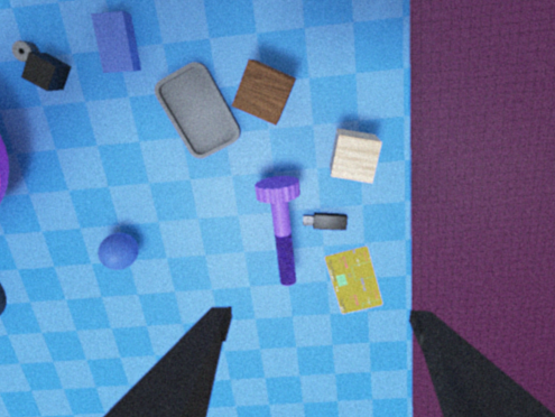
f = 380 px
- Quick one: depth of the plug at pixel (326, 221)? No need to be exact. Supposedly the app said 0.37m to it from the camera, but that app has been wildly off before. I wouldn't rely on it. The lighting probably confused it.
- Roughly 0.43m.
